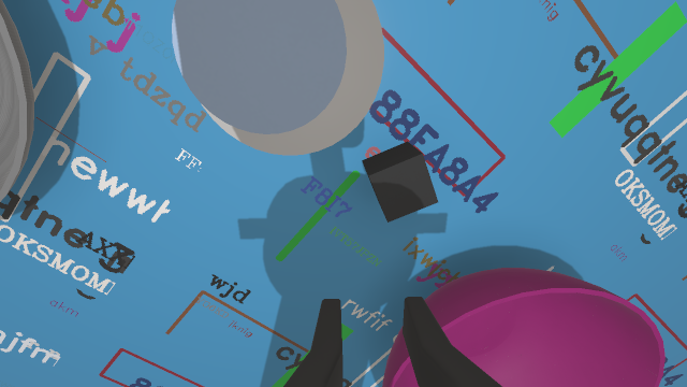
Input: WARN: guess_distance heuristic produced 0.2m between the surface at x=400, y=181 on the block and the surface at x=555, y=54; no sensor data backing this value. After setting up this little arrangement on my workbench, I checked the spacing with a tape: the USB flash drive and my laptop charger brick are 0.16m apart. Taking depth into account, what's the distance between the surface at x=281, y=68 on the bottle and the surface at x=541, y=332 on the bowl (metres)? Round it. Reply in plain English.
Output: About 0.3m, straight-line.
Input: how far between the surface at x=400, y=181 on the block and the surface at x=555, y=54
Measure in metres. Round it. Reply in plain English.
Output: Around 0.12m.
